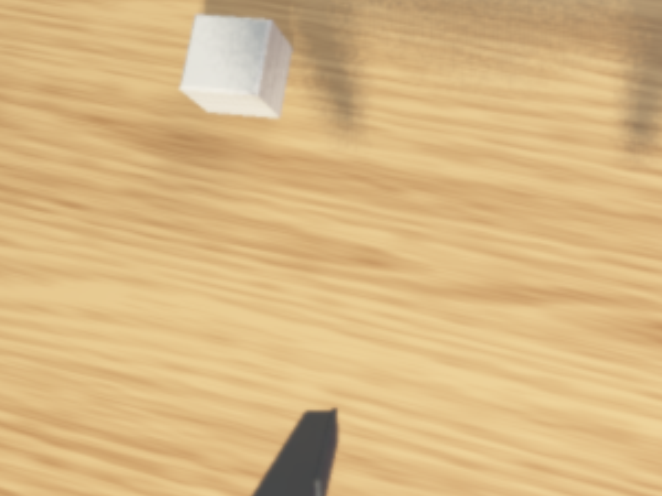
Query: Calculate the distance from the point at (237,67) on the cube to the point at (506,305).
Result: 101 mm
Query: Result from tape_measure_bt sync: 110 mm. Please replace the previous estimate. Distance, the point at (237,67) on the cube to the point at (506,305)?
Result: 110 mm
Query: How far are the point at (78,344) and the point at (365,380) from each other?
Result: 93 mm
